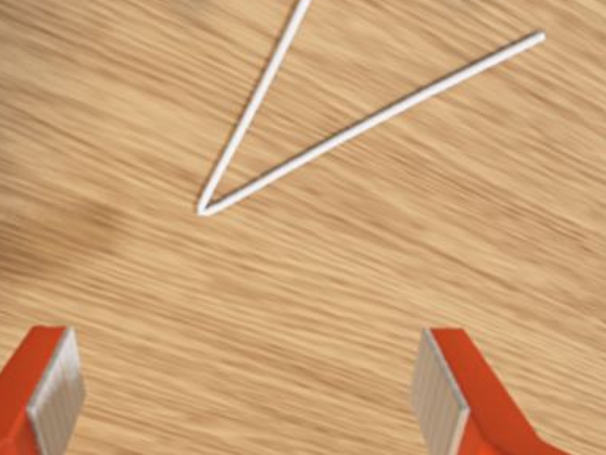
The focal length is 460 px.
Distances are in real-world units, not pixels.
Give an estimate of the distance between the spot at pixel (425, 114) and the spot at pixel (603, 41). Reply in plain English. Straight line: 6.9 cm.
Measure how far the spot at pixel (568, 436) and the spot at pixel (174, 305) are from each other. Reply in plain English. Estimated: 24.7 cm.
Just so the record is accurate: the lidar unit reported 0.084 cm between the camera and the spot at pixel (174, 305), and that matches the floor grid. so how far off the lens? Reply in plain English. I think there's been a mix-up: it looks like 22.2 cm, not 0.084 cm.
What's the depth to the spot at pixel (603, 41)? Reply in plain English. It's 18.5 cm away.
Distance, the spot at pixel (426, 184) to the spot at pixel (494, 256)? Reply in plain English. I get 5.4 cm.
